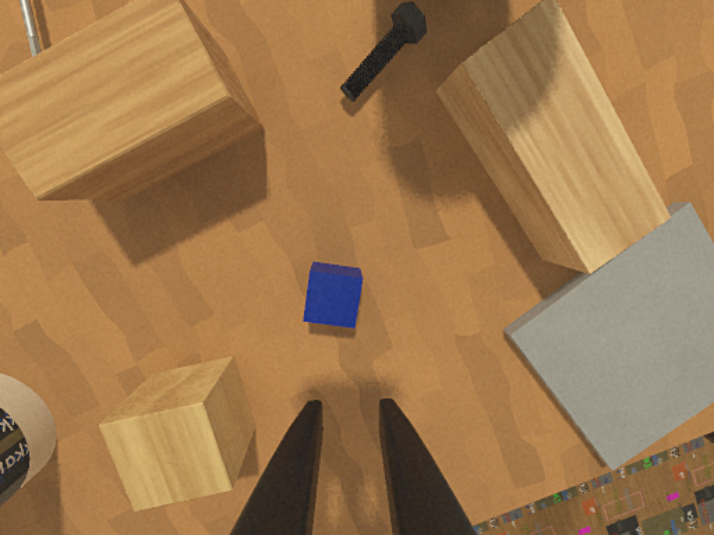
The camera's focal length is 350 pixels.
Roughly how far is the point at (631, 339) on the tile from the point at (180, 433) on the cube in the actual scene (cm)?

20 cm

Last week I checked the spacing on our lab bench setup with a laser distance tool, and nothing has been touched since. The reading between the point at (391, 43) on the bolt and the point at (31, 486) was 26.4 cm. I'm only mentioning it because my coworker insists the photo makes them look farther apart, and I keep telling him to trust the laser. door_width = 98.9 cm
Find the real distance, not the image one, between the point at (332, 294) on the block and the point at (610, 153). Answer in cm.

11.3 cm

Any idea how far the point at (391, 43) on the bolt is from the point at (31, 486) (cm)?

26.4 cm

